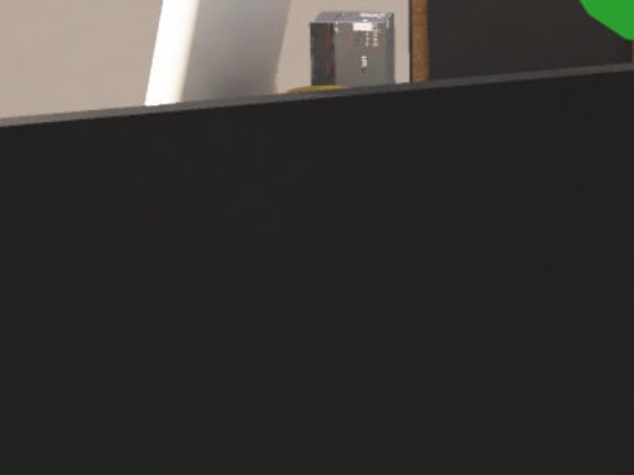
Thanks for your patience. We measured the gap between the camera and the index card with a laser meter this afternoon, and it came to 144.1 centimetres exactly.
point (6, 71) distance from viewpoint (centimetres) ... 520.4
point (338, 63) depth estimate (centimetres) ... 184.4
